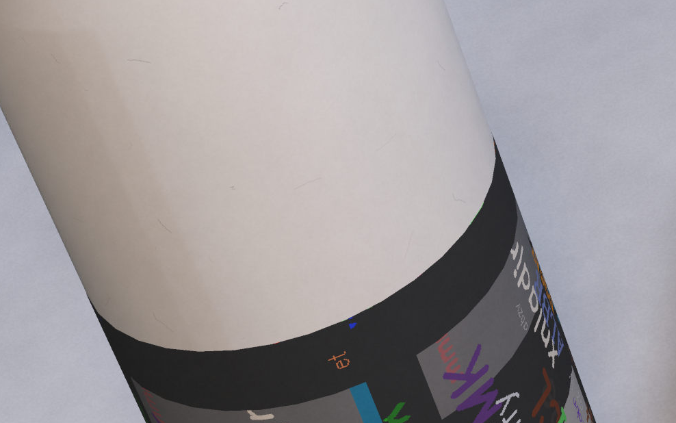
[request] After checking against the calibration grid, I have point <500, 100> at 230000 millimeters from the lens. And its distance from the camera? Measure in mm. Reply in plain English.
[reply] I think there's been a mix-up: it looks like 951 millimeters, not 230000 millimeters.
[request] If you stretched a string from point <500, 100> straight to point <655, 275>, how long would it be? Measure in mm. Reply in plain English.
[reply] The distance is about 106 millimeters.
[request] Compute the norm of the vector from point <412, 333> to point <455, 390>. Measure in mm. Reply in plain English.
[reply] Looks like 18 millimeters.
